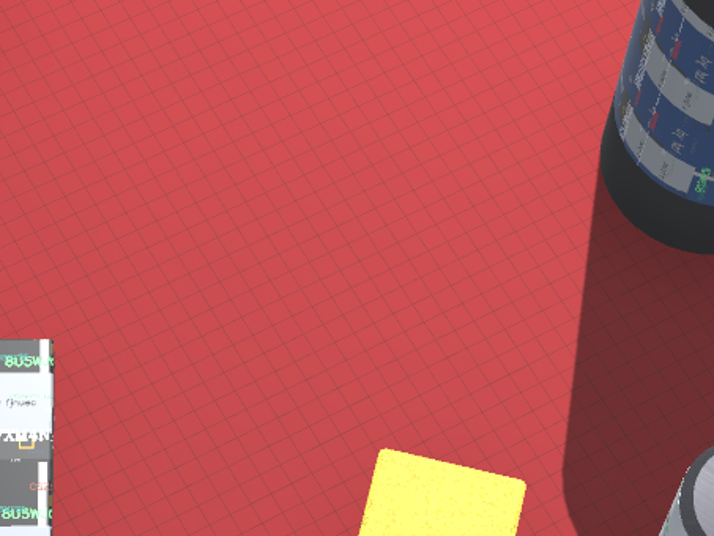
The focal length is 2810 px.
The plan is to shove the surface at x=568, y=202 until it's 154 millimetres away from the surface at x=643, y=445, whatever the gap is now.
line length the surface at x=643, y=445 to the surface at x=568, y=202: 113 millimetres
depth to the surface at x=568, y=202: 1162 millimetres
